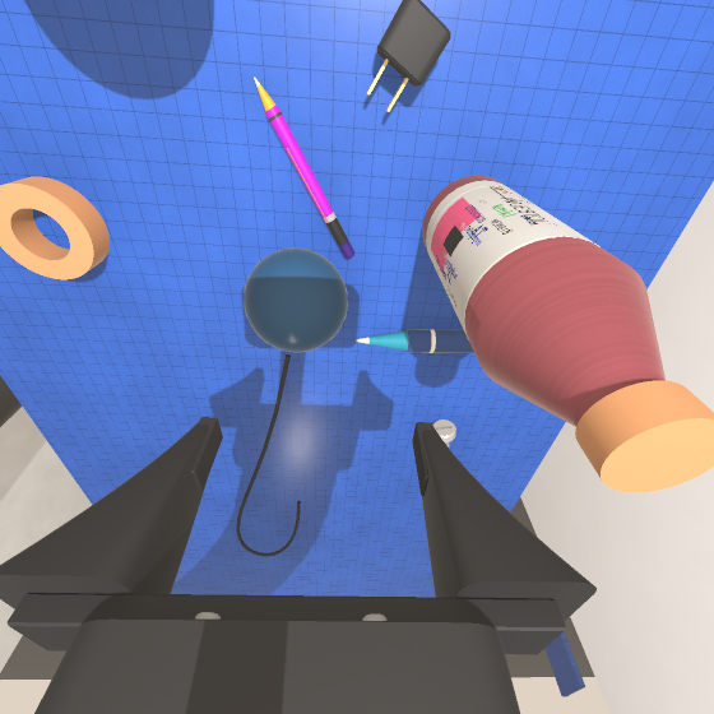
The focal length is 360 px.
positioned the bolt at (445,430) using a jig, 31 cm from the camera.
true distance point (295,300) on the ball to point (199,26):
13 cm
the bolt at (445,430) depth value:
31 cm
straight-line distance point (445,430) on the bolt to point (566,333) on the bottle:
22 cm
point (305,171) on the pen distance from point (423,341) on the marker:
13 cm
